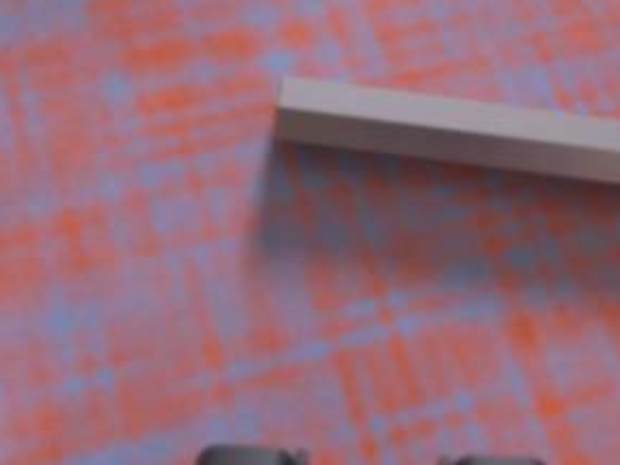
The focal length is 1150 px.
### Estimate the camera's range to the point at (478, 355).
around 12.3 centimeters

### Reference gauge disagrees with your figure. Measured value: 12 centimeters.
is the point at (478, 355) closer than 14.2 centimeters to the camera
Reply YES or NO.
YES

